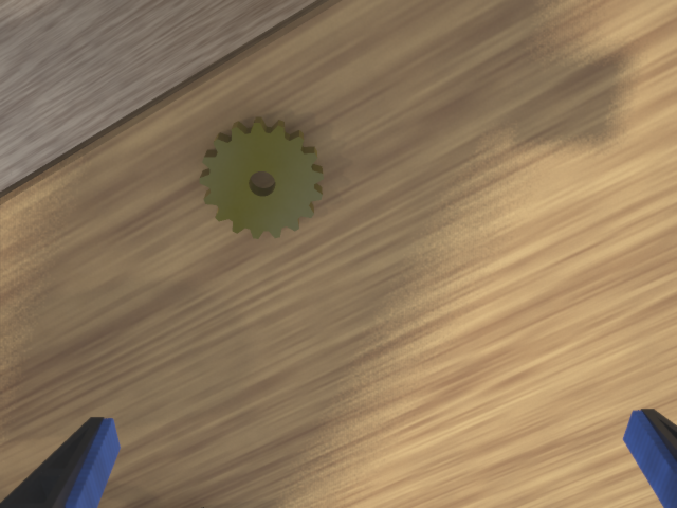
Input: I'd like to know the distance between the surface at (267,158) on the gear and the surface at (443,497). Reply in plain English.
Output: 206 millimeters
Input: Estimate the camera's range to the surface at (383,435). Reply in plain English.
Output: It's 279 millimeters away.
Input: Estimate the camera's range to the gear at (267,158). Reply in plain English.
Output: About 203 millimeters.
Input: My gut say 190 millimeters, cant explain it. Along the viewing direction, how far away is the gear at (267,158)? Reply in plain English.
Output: It's roughly 203 millimeters from the lens.
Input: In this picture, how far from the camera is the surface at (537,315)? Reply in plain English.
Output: 251 millimeters or so.
